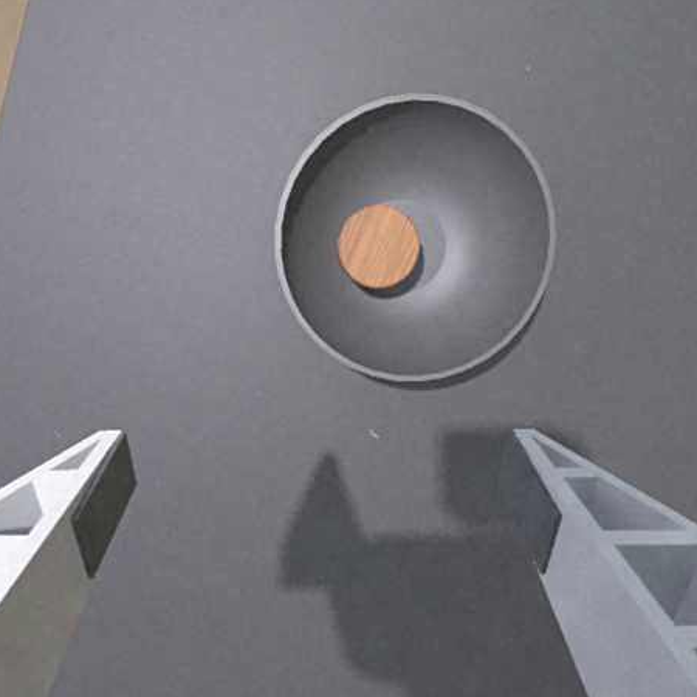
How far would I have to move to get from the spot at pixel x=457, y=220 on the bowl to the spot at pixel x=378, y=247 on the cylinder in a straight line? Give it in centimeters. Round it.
6
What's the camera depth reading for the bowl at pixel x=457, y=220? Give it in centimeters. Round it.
31
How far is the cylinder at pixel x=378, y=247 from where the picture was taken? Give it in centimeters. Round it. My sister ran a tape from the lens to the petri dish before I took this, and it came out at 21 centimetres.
28
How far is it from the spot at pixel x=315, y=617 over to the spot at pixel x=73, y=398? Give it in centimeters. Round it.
22
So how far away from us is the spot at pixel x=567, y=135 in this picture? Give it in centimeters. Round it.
31
